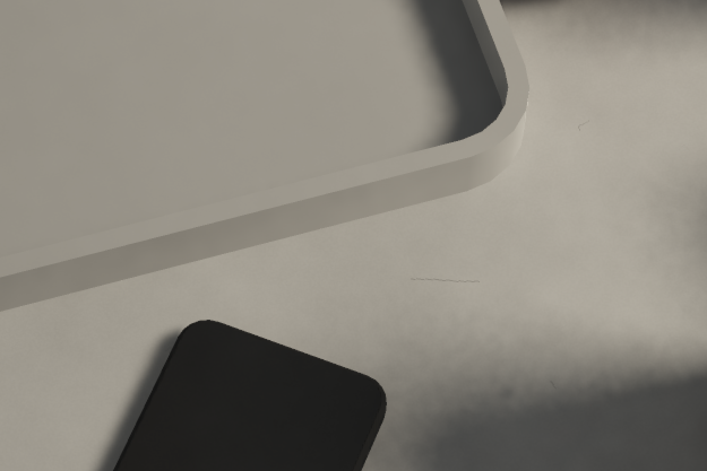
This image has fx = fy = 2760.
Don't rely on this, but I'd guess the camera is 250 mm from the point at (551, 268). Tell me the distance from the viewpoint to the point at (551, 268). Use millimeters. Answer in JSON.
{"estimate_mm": 933}
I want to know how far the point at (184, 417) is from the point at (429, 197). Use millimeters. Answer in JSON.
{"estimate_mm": 119}
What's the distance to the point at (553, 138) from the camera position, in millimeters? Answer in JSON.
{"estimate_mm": 958}
